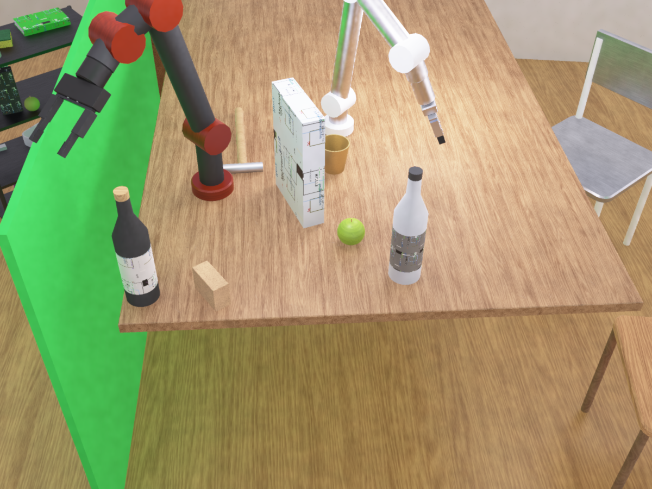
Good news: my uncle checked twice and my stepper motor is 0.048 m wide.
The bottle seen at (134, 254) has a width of 0.07 m.
